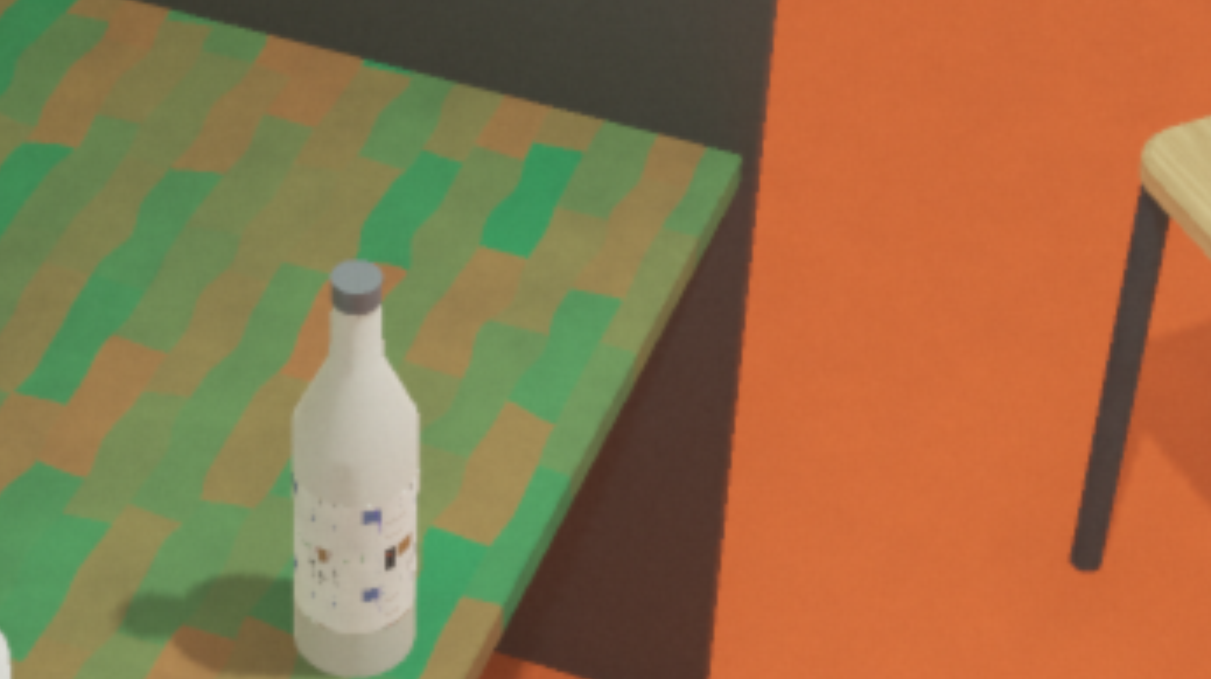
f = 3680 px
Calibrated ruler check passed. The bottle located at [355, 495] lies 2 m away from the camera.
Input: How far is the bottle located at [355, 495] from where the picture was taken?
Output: 2 m.
